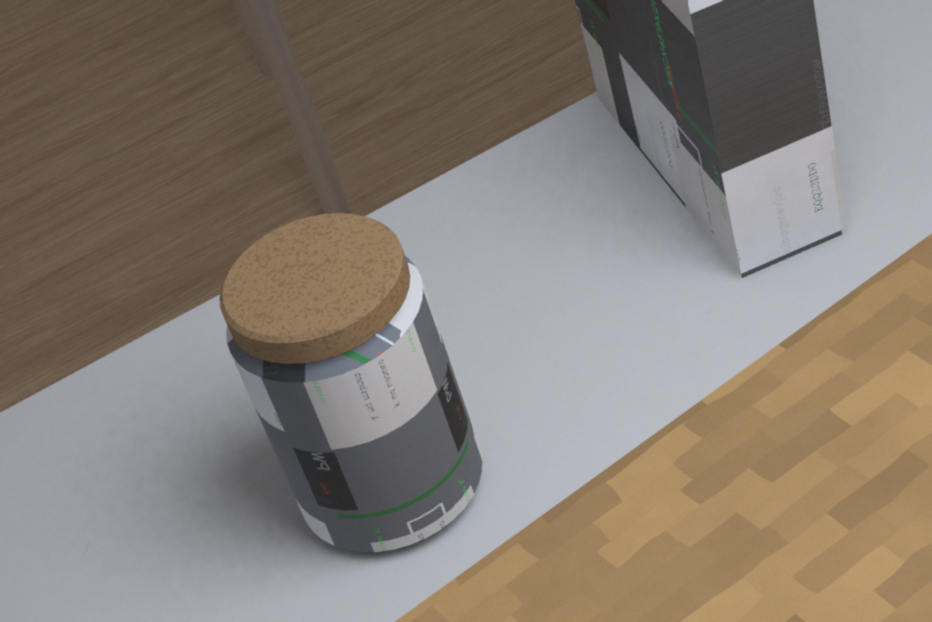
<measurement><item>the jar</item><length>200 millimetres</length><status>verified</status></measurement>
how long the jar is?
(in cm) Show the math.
Physical size = 20.0 cm (given)
Answer: 20.0 cm
